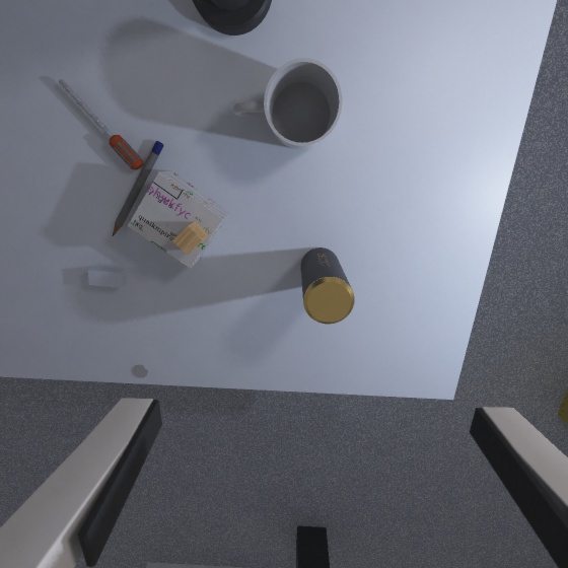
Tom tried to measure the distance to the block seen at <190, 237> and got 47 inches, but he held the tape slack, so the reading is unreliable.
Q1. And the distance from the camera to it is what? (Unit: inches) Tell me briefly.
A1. Close to 15 inches.

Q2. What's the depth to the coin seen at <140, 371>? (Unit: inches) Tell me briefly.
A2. 21.1 inches or so.

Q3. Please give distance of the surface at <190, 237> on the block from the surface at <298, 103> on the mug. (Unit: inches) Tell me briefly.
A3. About 8.1 inches apart.

